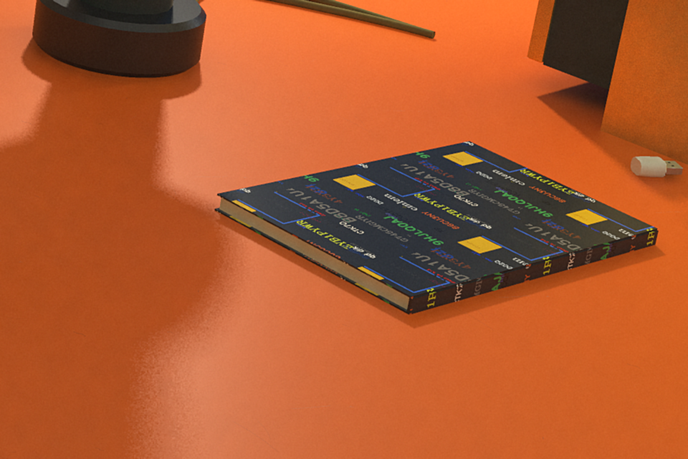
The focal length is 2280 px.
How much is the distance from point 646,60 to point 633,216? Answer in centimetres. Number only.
15
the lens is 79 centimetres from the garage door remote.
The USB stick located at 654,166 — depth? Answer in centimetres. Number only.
139
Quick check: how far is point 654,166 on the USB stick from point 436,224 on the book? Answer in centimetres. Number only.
21
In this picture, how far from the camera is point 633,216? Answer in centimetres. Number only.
133
